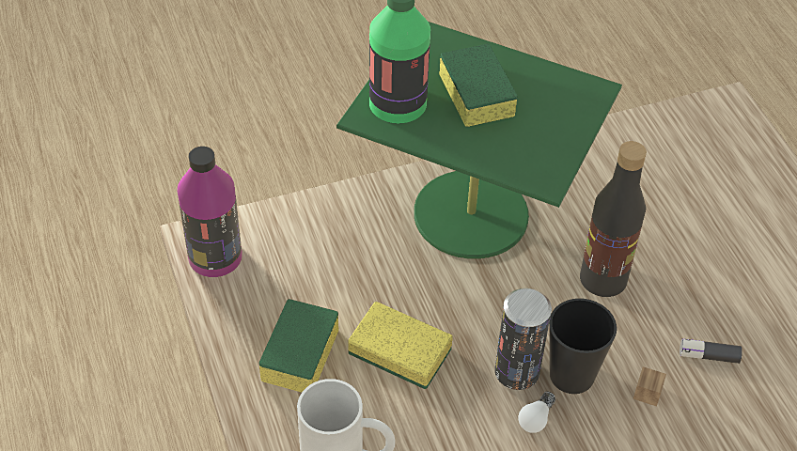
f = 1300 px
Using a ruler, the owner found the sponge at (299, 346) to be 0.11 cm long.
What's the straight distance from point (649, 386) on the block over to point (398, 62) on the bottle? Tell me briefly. Just about 0.47 metres.
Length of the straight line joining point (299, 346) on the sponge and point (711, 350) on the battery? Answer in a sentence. They're about 0.49 metres apart.
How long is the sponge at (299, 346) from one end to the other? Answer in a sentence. It looks closer to 0.11 metres, so I'd double-check that 0.11 cm.
